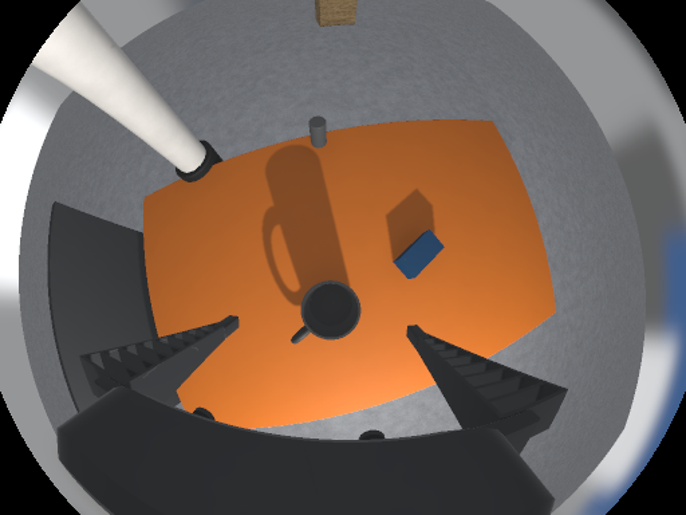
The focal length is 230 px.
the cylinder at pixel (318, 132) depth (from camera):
336 mm
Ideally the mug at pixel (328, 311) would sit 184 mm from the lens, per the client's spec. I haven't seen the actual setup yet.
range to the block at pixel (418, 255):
336 mm
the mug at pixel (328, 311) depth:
347 mm
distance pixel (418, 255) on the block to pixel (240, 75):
1664 mm
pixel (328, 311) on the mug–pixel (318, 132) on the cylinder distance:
291 mm
